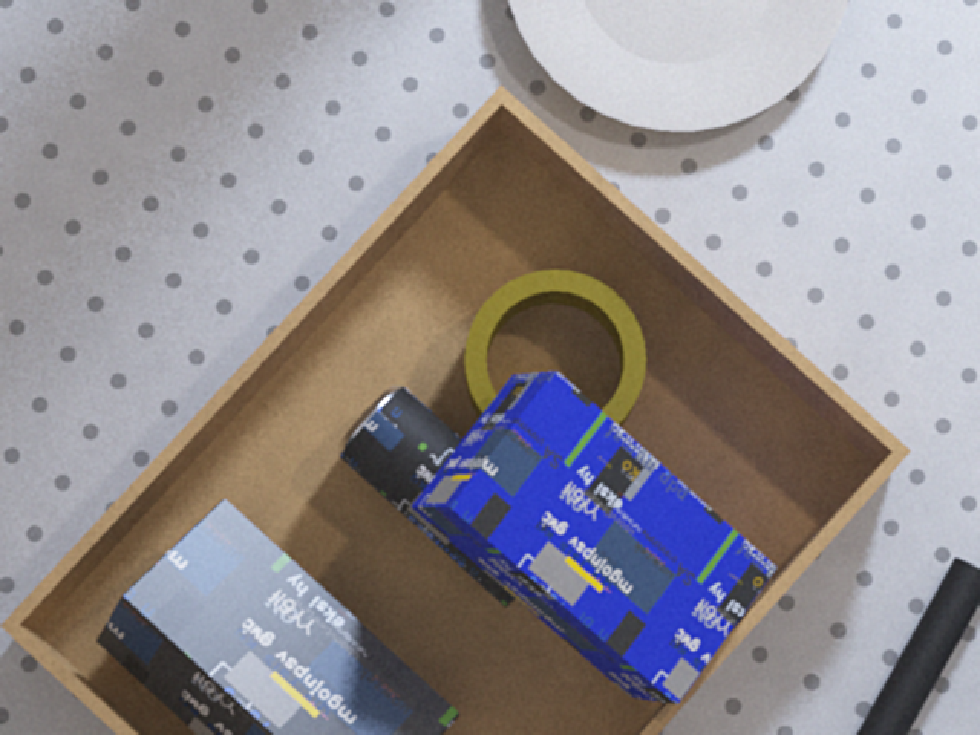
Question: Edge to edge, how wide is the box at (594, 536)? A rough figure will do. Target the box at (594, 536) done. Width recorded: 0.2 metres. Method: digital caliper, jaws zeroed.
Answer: Measured across, the box at (594, 536) comes to 0.2 metres.

